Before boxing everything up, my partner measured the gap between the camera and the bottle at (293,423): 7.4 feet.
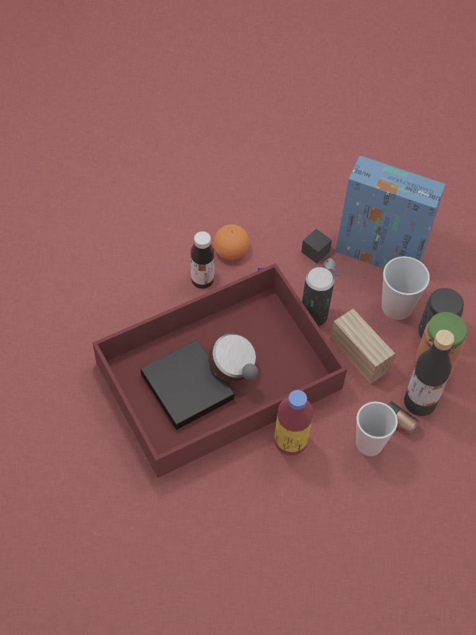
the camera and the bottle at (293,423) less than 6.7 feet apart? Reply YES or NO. NO
